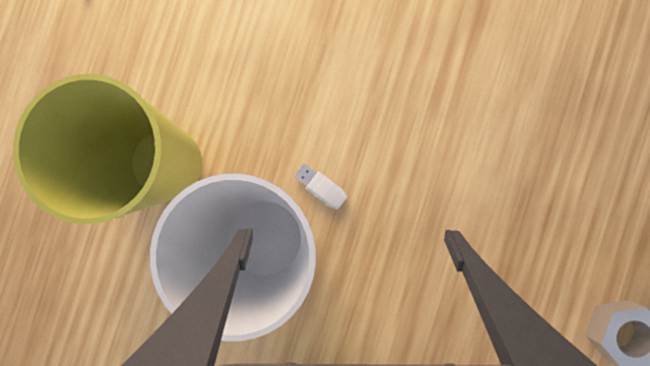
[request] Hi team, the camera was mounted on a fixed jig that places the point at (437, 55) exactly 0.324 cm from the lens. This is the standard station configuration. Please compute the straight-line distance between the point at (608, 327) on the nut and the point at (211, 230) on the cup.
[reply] 0.27 m
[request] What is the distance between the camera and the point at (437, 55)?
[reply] Roughly 0.324 m. The 0.324 cm figure must have the wrong number or unit.
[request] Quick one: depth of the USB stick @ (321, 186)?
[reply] 0.315 m
